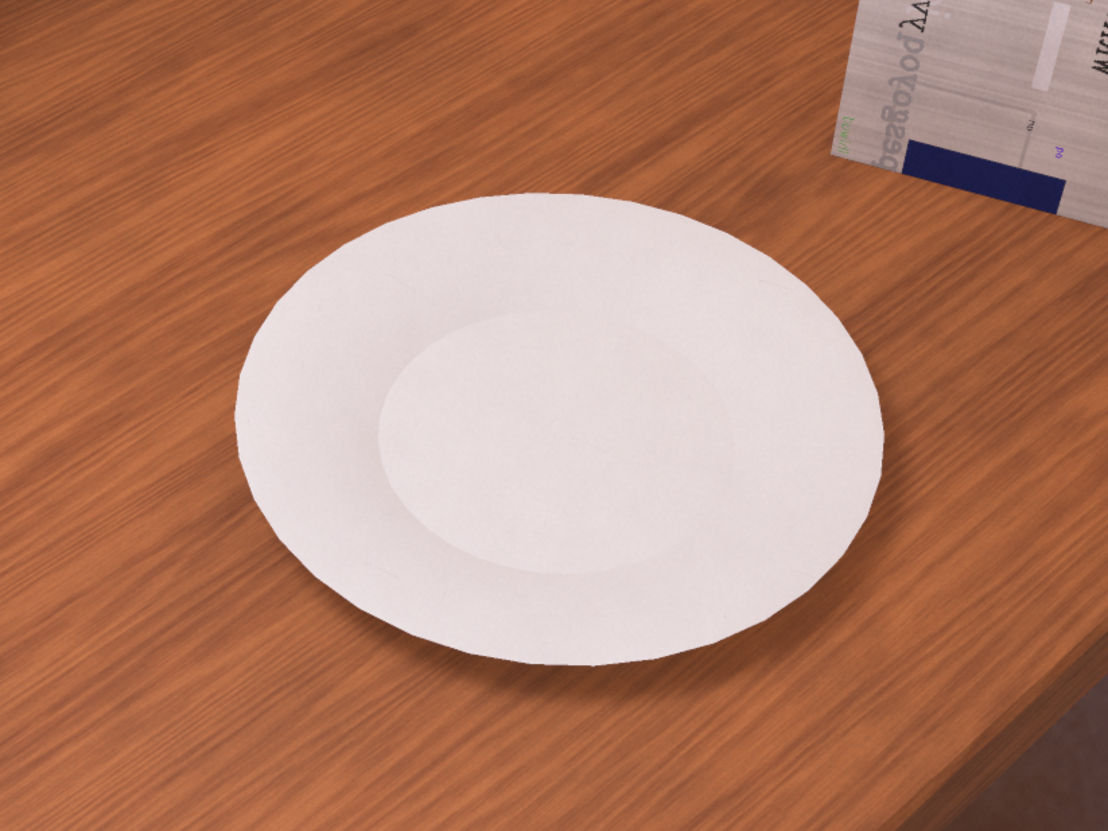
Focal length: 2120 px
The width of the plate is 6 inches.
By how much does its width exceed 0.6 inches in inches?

That comes to 5.4 inches.

